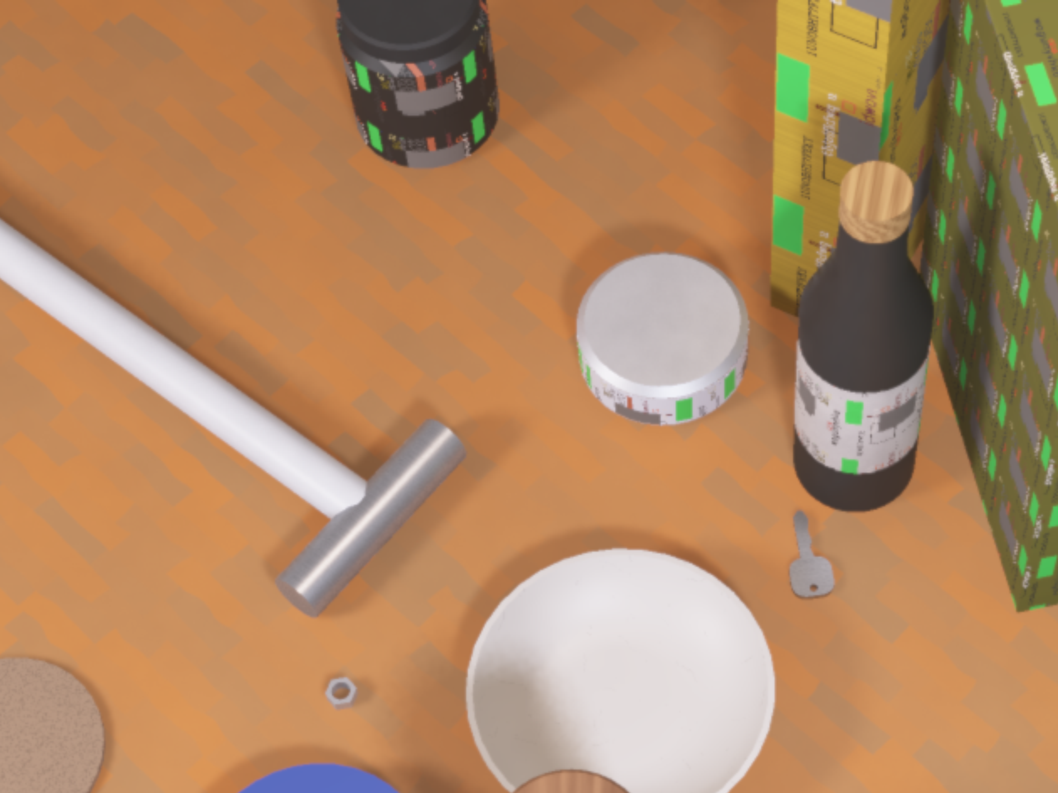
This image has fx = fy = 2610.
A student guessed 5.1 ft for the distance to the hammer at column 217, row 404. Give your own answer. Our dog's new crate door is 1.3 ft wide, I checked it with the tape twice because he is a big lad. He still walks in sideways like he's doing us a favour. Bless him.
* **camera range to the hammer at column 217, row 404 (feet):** 4.2
